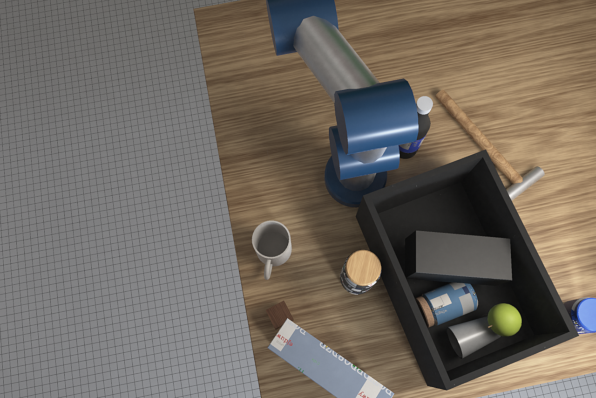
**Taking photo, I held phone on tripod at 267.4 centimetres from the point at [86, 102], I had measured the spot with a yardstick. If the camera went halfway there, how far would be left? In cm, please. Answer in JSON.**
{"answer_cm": 133.7}

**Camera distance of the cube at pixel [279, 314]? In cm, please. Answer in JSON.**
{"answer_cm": 137.3}

